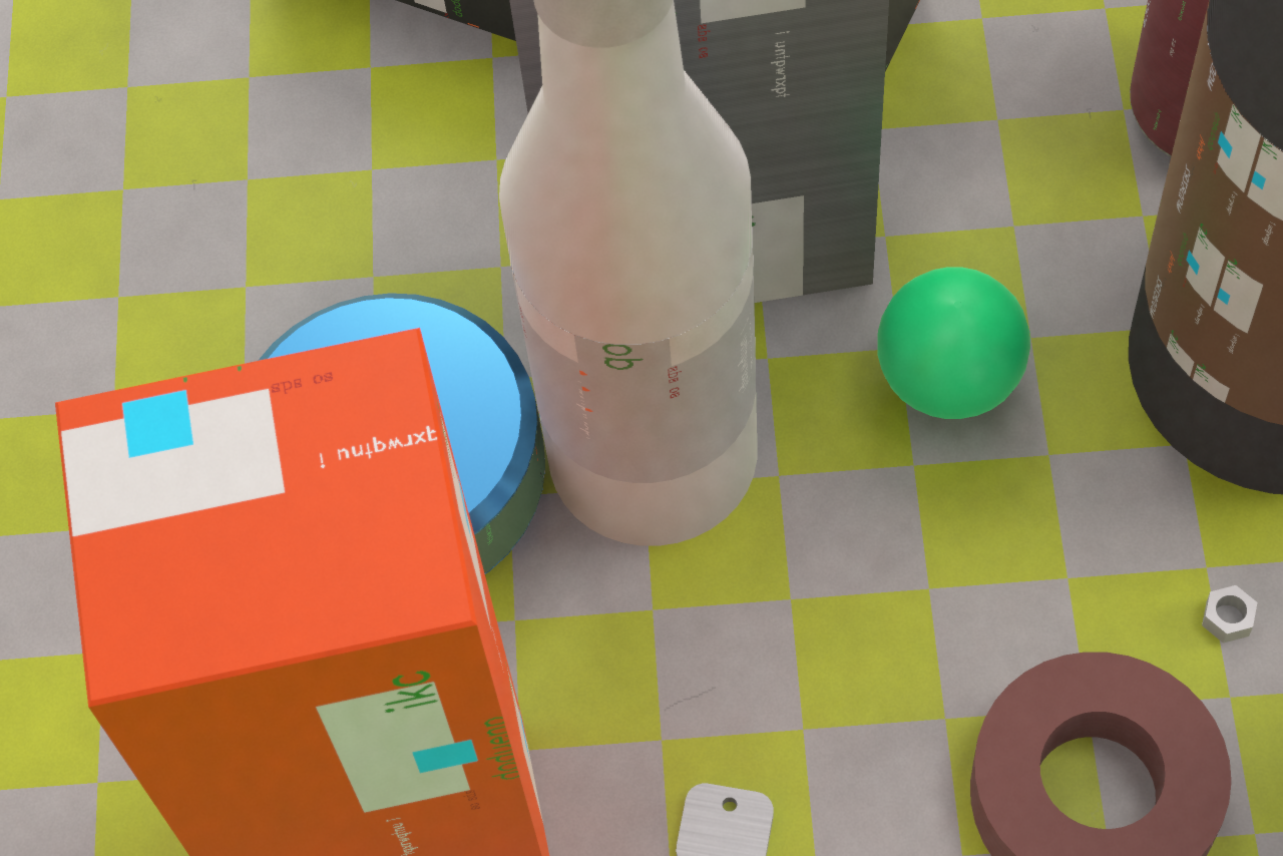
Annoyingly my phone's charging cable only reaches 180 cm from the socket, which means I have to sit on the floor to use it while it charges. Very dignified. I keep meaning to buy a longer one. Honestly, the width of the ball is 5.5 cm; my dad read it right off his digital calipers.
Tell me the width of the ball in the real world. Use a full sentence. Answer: The true width of the ball is 5.5 cm.
